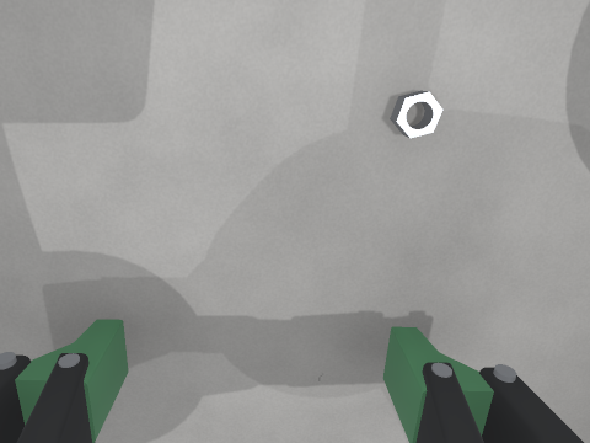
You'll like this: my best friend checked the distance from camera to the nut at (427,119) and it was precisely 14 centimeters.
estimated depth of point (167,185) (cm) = 14.2
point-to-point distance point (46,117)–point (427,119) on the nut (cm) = 12.9
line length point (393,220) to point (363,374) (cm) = 7.3
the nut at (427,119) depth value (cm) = 14
